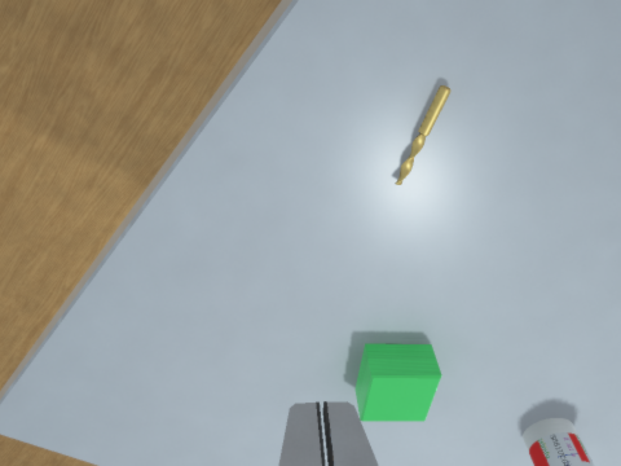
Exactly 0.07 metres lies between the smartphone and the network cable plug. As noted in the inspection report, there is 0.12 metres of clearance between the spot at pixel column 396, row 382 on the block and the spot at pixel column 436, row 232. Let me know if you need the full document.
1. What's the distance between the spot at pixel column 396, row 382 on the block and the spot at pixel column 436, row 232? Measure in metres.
0.12 metres
